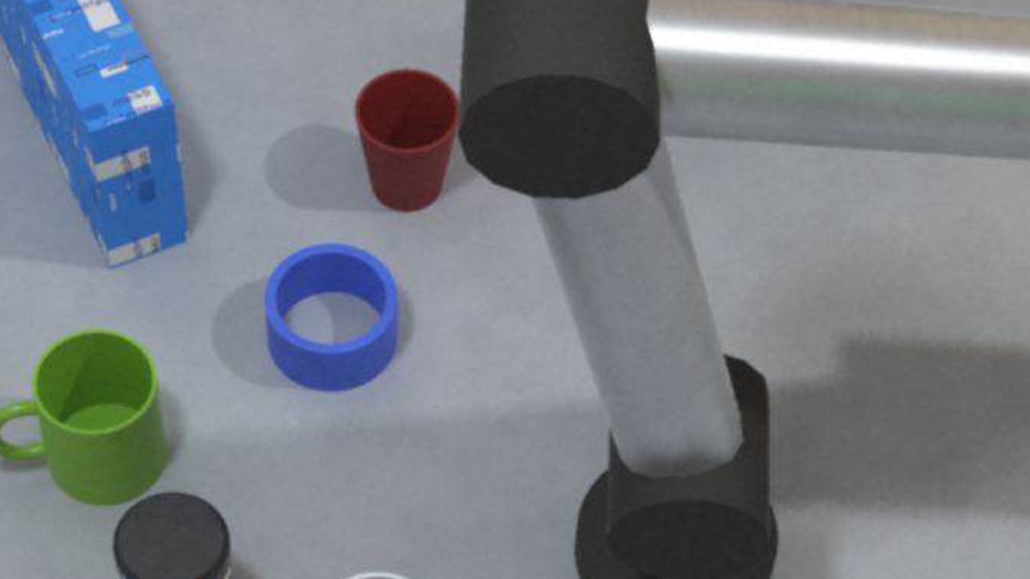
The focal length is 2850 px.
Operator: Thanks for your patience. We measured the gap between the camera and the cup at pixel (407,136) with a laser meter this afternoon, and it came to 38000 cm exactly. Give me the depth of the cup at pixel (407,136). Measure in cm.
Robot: 38000 cm can't be right. It looks like about 205 cm.
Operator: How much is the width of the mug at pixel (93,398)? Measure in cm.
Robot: Probably around 11 cm.
